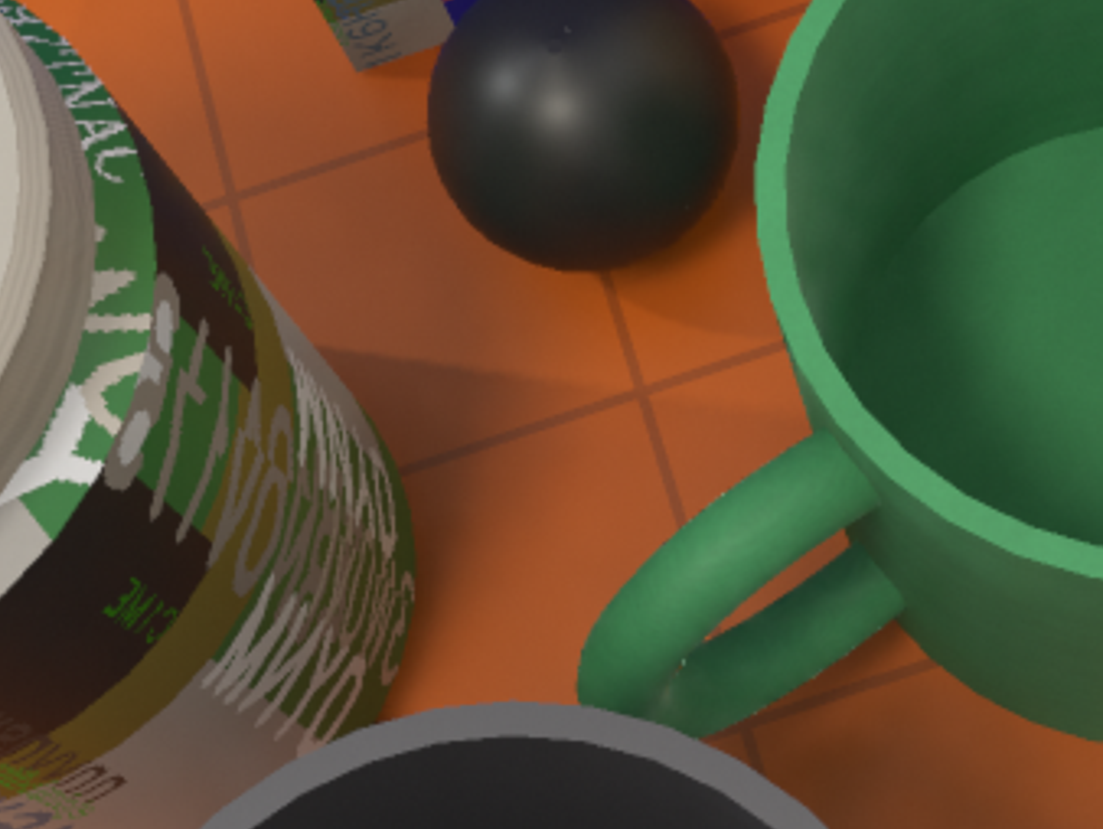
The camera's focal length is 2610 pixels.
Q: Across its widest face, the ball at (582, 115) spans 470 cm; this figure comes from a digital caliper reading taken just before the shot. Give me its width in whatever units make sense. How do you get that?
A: 470 cm can't be right, so I'll go by the picture.
Depth: about 32.2 cm
Edge pixels: (473, 5), (693, 224)
Size in pixels = sqrt((693 - 473)^2 + (224 - 5)^2) = 310 px
Physical size = depth * size in pixels / focal length = 32.2 * 310 / 2610 = 3.8 cm
